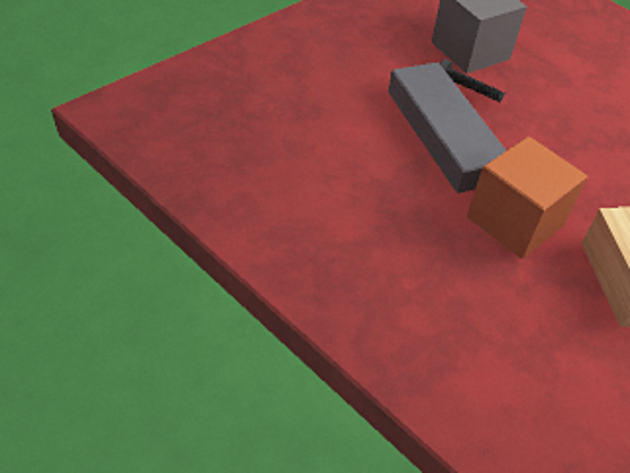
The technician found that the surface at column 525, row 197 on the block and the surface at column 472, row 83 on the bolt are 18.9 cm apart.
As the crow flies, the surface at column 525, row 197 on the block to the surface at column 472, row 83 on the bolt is 18.9 cm.
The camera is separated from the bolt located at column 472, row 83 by 62.6 cm.
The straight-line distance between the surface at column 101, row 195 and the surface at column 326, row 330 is 137.3 cm.
